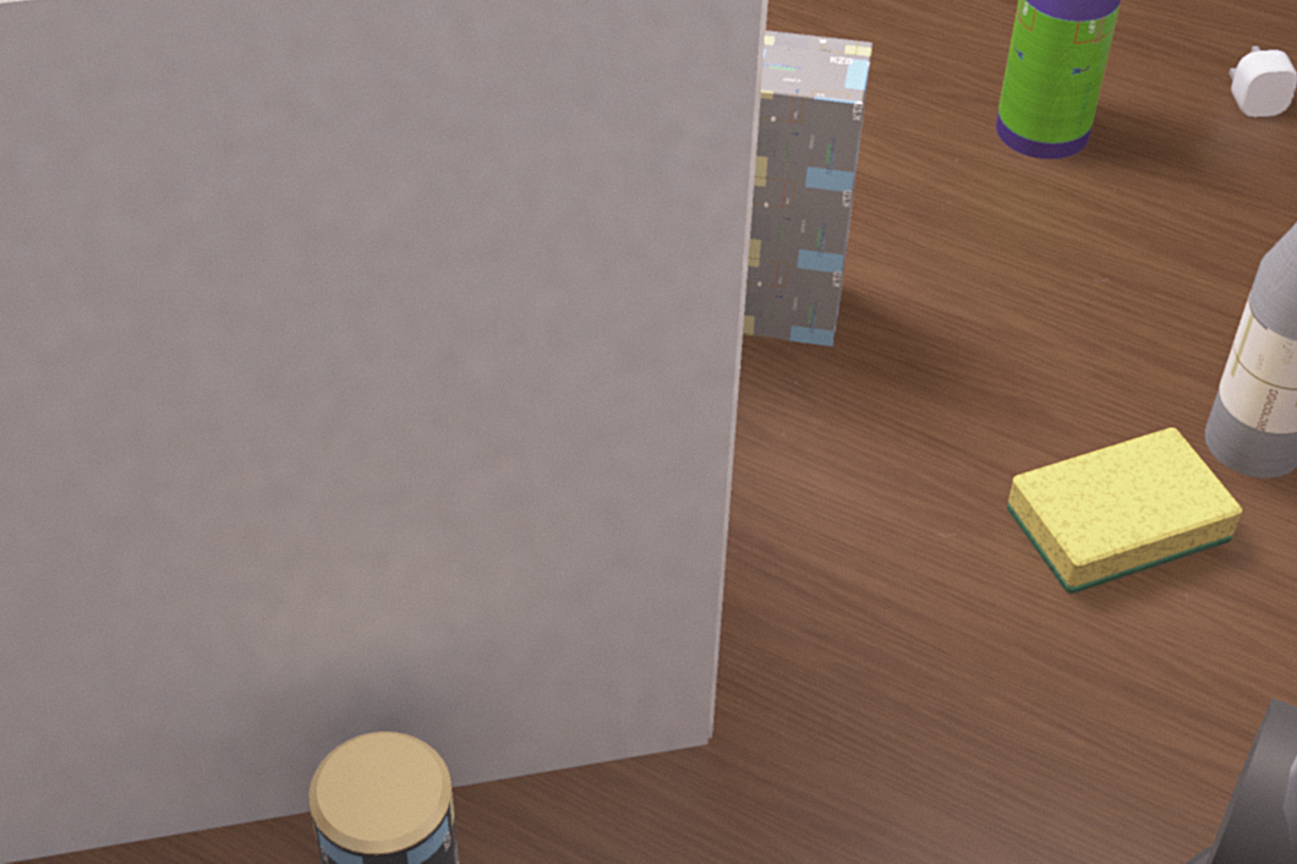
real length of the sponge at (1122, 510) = 11.7 centimetres
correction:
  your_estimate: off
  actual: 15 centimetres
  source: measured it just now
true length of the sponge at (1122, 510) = 15 centimetres
